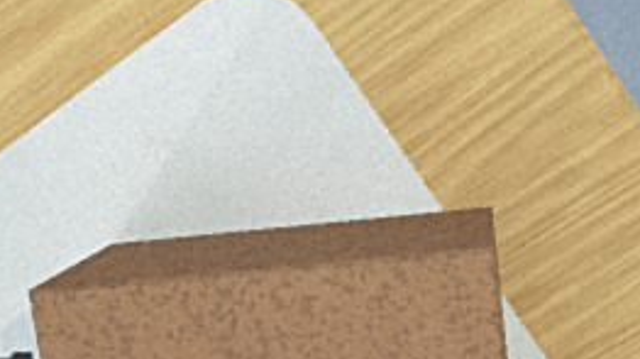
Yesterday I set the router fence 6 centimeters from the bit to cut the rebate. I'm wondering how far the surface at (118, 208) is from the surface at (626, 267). Just about 11.1 centimeters.
